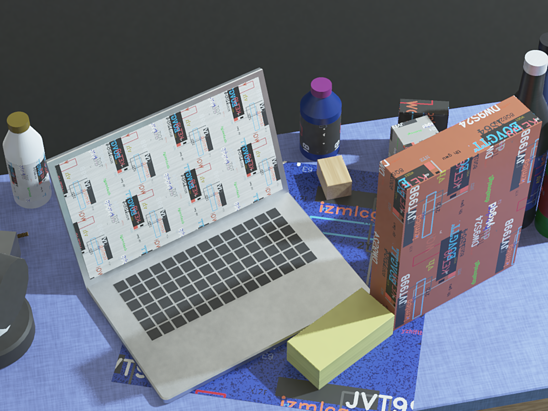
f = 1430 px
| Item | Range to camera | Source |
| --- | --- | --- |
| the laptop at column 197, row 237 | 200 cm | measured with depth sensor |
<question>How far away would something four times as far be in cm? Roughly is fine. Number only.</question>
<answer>800</answer>
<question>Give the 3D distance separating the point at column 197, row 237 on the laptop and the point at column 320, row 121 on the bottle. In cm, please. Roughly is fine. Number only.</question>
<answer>24</answer>
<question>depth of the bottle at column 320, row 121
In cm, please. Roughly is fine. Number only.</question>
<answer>205</answer>
